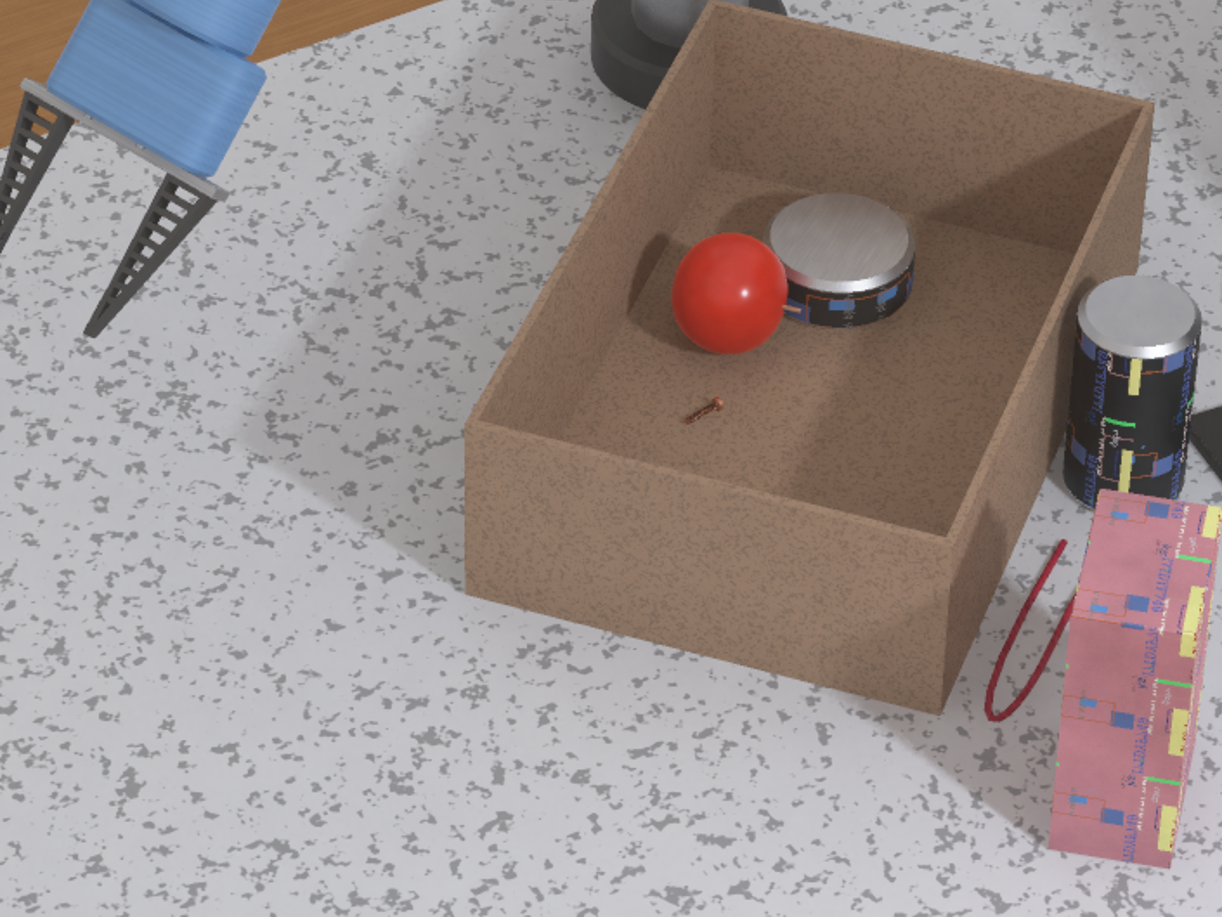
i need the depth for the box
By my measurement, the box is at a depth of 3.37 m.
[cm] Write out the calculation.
Depth ≈ 337.0 cm, as given
No estimate is needed, so the answer is 337.0 cm.
